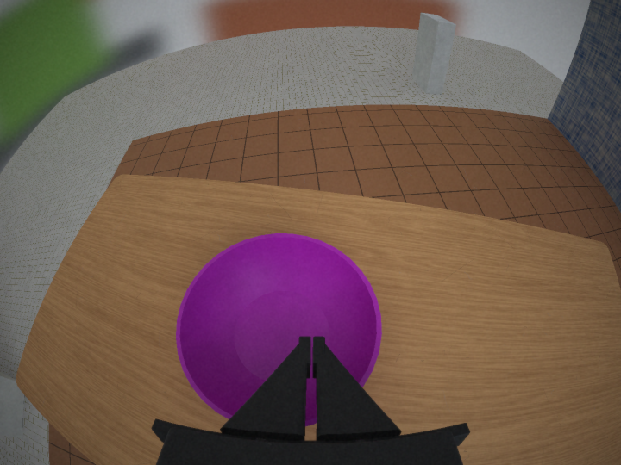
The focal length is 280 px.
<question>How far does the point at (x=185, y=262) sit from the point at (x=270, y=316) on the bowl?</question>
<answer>92 mm</answer>
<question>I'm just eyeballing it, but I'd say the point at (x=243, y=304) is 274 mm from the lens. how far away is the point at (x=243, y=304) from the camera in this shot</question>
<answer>192 mm</answer>
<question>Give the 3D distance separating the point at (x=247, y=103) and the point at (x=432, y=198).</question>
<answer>2082 mm</answer>
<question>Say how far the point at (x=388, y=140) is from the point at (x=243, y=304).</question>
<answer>238 mm</answer>
